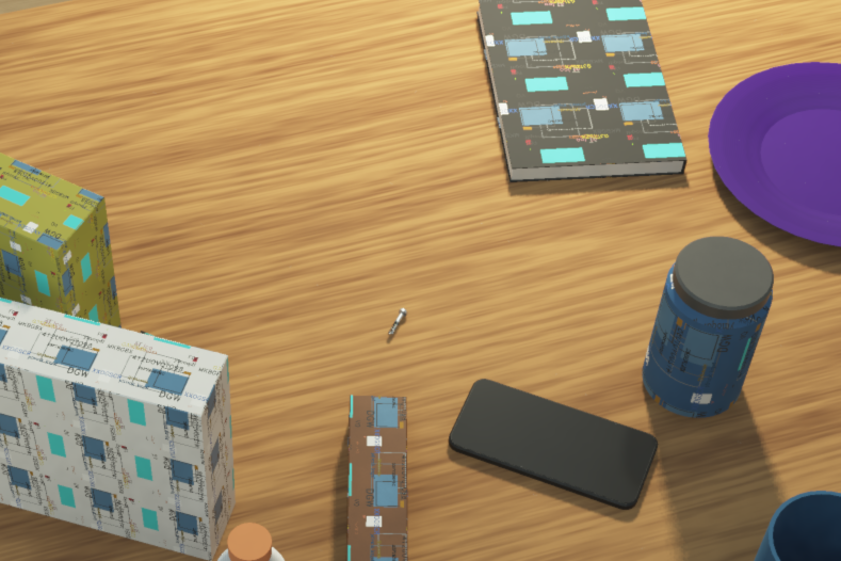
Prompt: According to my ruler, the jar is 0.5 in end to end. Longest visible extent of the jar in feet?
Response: That 0.5 in doesn't fit this picture. I'd estimate 0.5 feet.

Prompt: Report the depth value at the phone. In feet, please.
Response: 4.4 feet

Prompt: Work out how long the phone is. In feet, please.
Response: 0.5 feet

